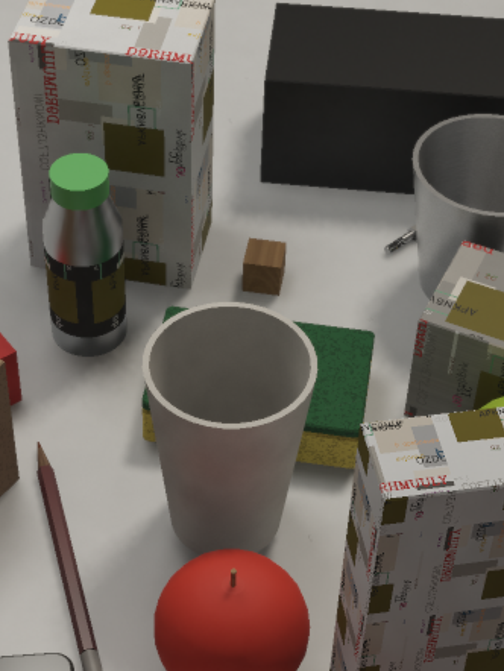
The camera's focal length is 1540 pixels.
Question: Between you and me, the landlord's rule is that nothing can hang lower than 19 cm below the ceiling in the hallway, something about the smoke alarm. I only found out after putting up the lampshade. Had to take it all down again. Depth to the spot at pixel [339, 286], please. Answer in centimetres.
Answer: The camera is 89.5 cm from the spot at pixel [339, 286].

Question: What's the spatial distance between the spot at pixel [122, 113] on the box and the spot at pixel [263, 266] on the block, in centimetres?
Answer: Looks like 12.6 cm.

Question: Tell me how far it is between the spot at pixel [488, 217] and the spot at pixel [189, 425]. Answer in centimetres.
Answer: 22.8 cm or so.

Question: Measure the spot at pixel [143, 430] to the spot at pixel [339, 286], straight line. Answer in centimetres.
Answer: roughly 16.2 cm

